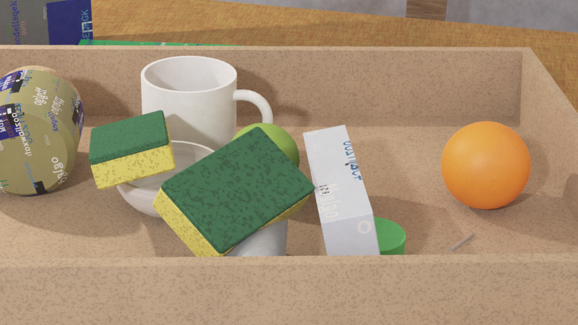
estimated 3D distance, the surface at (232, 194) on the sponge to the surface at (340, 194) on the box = 8.1 cm
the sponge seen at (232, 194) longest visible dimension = 10.7 cm
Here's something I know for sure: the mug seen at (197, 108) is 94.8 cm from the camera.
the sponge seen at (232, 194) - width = 6.9 cm
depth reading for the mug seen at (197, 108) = 94.8 cm
